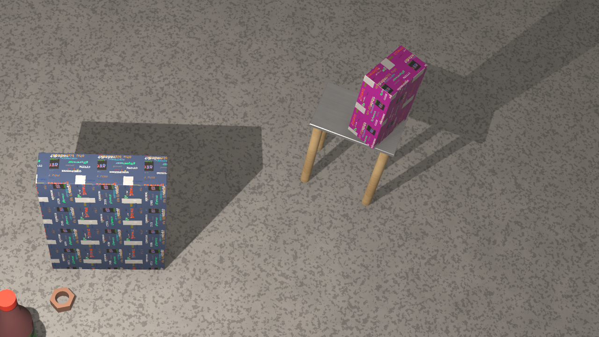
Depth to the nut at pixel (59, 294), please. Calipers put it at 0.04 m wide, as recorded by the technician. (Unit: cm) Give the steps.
Real size = 4.0 cm (given)
Endpoints: (50, 302), (74, 297)
Size in the image = √((74 - 50)² + (302 - 297)²) = 25 px
Focal length ≈ 930 px
Distance = focal length · real size / size in the image = 930 · 4.0 / 25 = 148.8 cm
